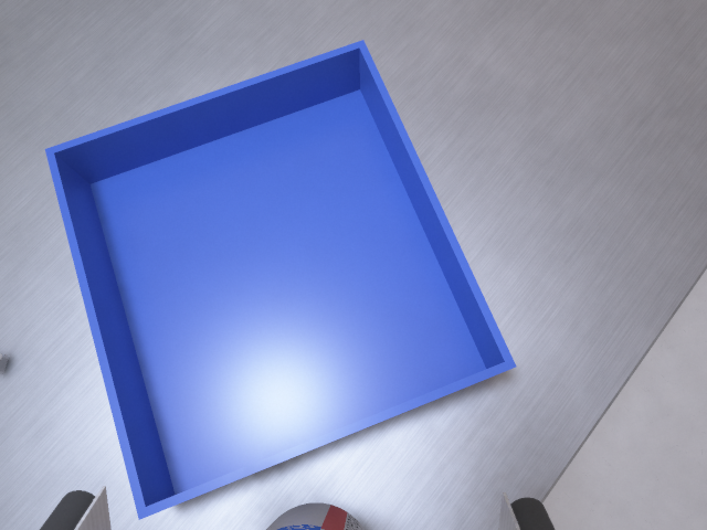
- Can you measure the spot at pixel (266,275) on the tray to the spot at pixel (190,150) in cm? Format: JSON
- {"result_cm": 10.2}
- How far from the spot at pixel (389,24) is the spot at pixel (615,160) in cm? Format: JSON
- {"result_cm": 18.3}
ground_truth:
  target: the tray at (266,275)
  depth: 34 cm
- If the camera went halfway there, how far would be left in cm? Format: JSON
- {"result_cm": 17}
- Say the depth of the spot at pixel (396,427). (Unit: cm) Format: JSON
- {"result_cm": 31.6}
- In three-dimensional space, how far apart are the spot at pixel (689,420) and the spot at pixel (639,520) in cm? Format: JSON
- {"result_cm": 22.7}
